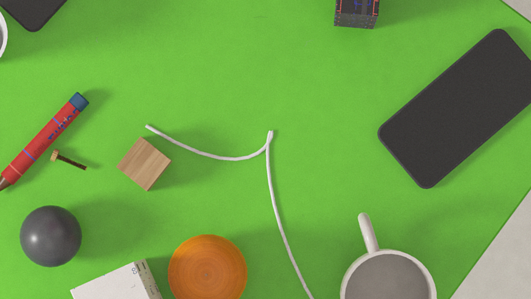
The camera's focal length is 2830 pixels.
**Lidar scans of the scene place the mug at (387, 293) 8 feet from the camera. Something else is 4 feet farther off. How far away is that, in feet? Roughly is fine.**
12

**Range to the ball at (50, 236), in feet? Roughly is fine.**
8

